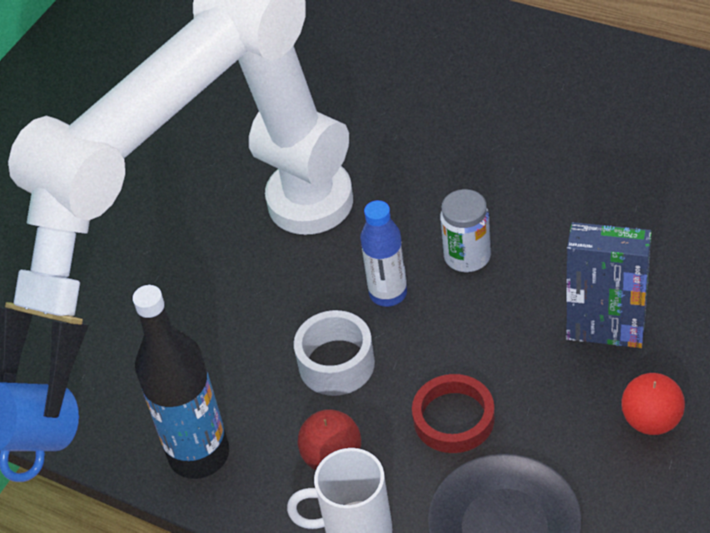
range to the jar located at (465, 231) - 1.9 m
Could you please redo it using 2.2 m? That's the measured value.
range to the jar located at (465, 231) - 2.2 m
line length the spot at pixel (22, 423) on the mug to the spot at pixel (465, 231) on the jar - 0.69 m
